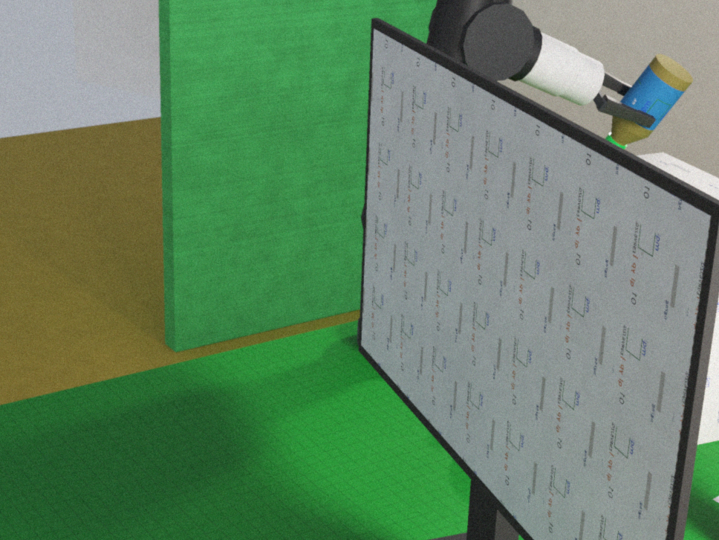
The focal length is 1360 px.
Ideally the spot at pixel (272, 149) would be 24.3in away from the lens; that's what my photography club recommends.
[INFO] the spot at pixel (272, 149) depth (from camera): 152.2in.
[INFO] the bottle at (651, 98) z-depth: 71.2in.
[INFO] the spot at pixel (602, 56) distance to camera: 201.3in.
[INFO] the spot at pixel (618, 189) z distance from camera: 37.8in.
